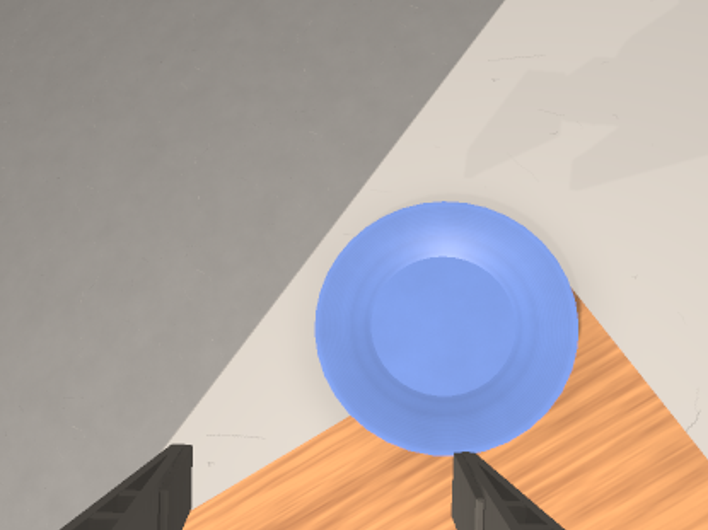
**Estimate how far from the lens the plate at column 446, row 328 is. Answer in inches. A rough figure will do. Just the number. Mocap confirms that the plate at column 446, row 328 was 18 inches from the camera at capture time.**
18

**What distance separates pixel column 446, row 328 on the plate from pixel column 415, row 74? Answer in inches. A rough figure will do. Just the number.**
42

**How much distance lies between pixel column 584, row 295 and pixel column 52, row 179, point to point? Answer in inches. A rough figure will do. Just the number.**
58

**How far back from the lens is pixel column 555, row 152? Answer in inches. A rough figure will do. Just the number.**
19

